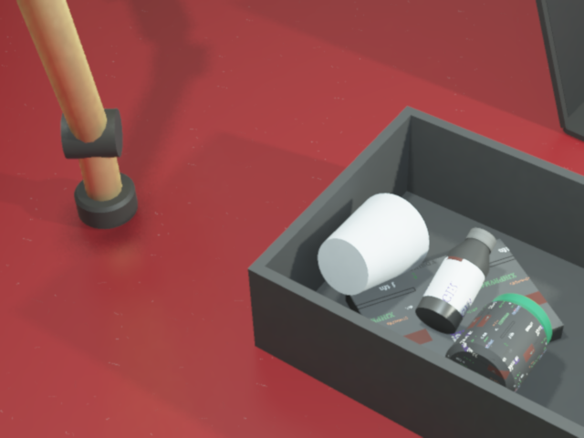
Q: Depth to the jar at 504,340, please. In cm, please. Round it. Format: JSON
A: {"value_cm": 102}
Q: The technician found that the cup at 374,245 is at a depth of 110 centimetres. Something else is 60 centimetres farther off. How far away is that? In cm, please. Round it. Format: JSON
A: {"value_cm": 170}
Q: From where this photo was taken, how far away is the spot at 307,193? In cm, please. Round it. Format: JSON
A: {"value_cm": 132}
